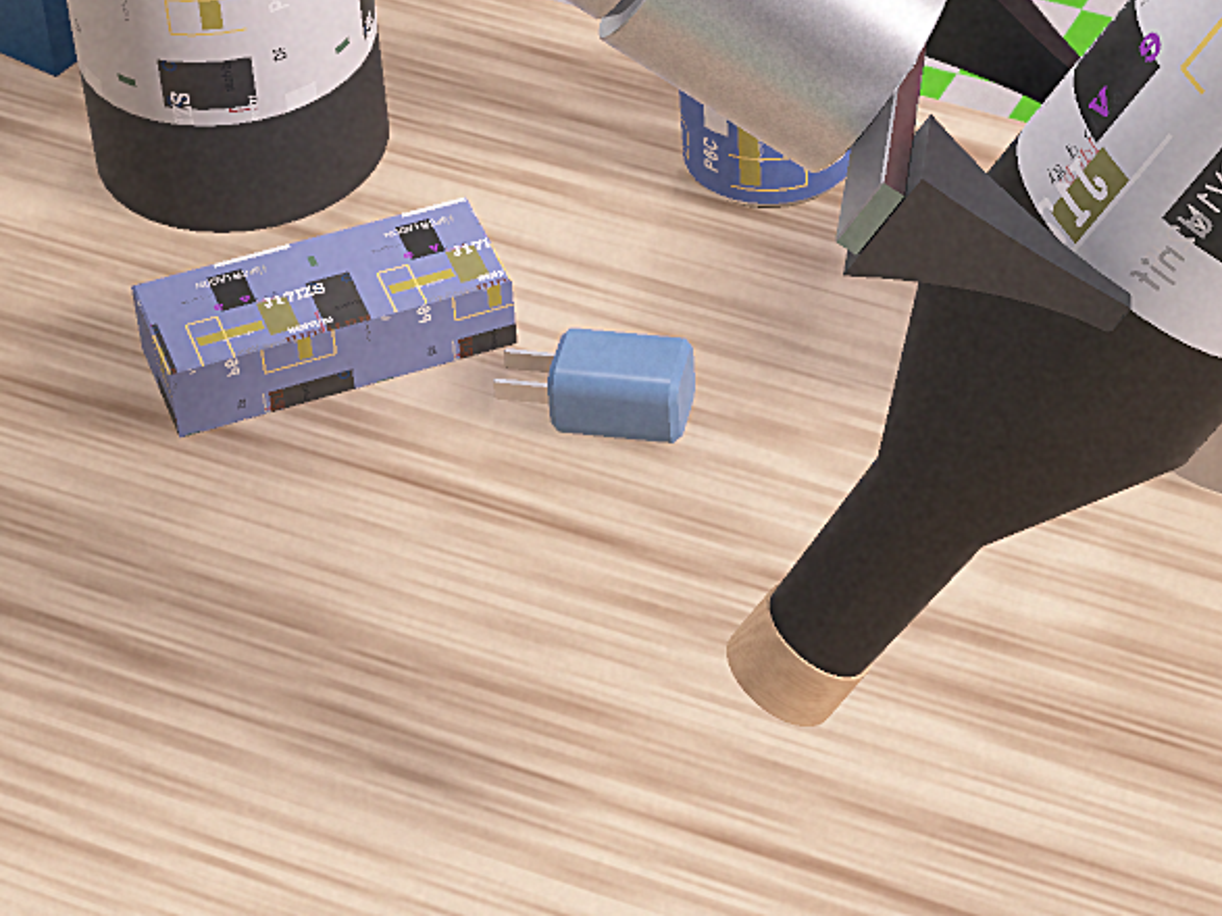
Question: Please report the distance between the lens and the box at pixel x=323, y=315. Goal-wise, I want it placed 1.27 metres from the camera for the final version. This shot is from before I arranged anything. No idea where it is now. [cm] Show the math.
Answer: Real size ≈ 10.1 cm
Endpoints: (149, 364), (501, 265)
Size in pixels = √((501 − 149)² + (364 − 265)²) = 366 px
Focal length ≈ 4020 px
Depth = focal length × real size ÷ size in pixels = 4020 × 10.1 ÷ 366 = 110.9 cm
